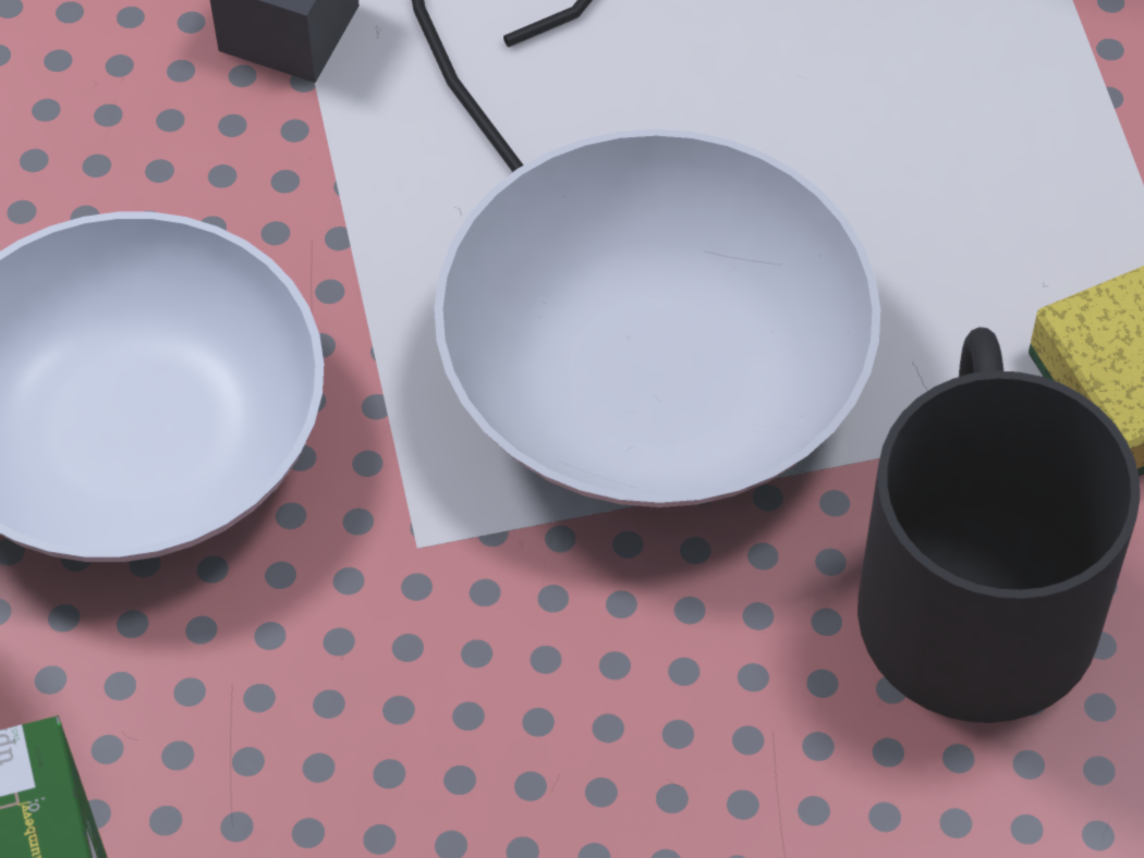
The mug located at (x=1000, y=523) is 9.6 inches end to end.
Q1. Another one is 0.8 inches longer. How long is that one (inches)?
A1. 10.4 inches

